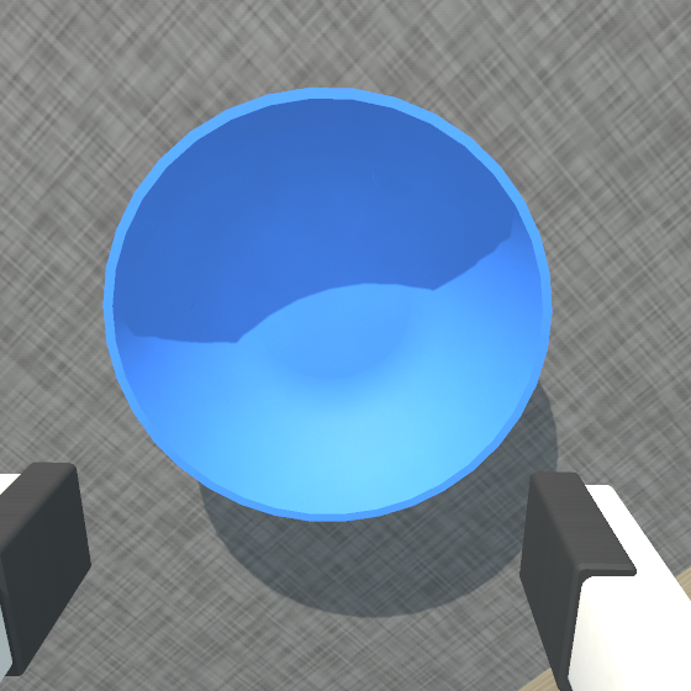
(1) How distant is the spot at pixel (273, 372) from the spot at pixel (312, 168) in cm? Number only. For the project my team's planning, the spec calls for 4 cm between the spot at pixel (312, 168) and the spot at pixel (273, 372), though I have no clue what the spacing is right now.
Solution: 8
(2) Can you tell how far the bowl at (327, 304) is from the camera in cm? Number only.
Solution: 24
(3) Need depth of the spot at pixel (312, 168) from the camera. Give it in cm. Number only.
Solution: 22
